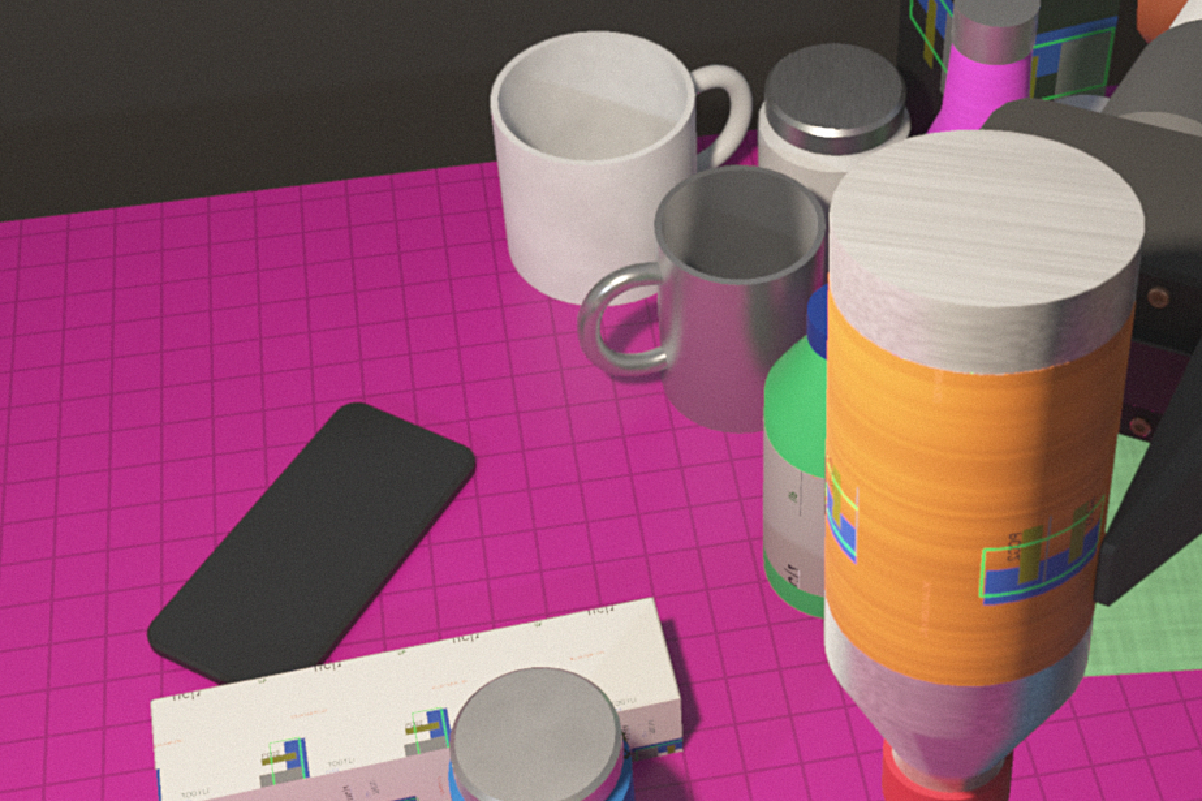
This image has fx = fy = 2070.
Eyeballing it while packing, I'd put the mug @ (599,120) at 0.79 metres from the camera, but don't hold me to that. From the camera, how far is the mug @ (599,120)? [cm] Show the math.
Physical size ≈ 9.4 cm
Opposite edges: (497, 79), (662, 198)
Size in the image = √((662 - 497)² + (198 - 79)²) = 203 px
Distance from the camera = focal length × physical size / size in the image = 2070 × 9.4 / 203 = 95.9 cm
